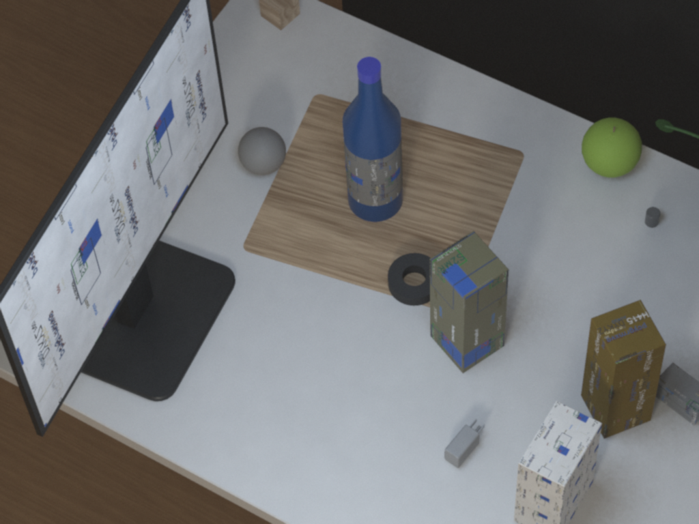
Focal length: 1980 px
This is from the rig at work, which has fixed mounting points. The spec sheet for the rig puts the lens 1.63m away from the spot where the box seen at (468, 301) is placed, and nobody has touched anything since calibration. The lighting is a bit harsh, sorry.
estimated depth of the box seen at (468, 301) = 1.63m
